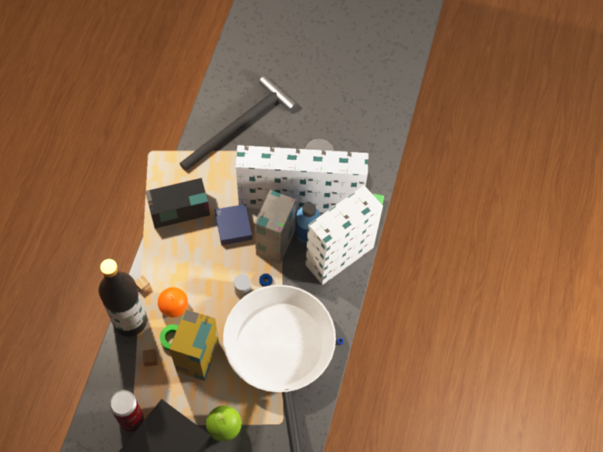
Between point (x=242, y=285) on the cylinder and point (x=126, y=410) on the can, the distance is 38cm.
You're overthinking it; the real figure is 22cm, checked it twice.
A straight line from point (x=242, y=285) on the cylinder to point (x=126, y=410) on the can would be 22cm long.
